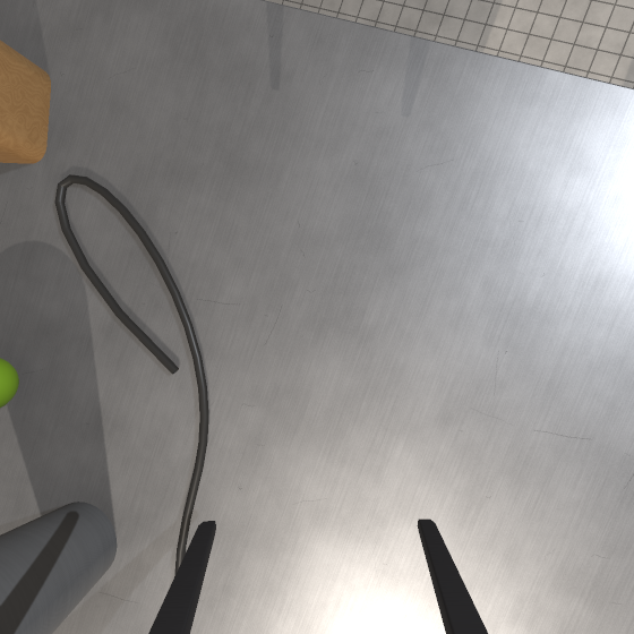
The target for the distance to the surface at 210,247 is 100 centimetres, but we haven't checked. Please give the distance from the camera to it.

Depth: 25.9 centimetres.

